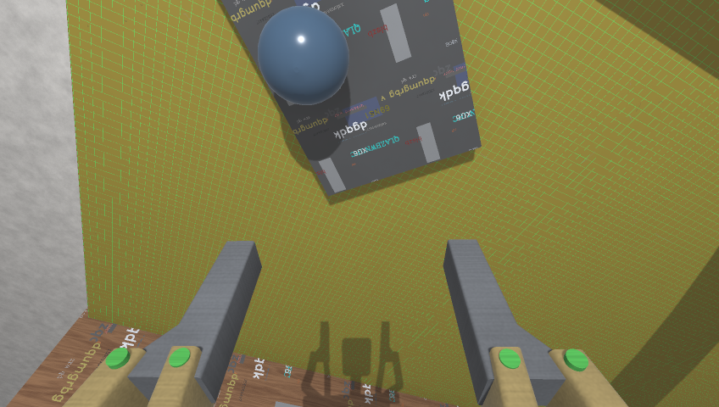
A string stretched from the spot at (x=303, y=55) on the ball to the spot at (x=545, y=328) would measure 552 mm.
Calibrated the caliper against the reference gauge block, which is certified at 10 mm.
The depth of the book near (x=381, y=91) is 295 mm.
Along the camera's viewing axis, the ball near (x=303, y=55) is 216 mm out.
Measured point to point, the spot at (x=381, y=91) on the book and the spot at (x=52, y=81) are 1348 mm apart.
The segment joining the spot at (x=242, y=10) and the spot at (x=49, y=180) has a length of 1574 mm.
